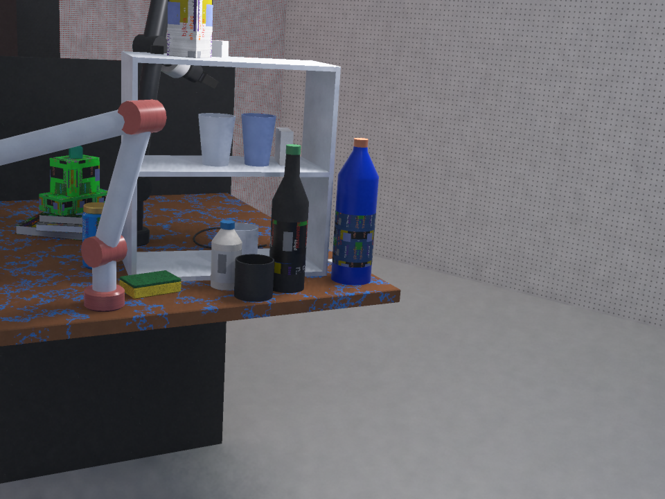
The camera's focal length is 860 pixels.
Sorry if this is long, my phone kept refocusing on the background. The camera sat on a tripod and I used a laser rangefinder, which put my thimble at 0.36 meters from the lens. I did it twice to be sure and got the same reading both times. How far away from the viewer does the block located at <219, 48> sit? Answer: 1.86 meters
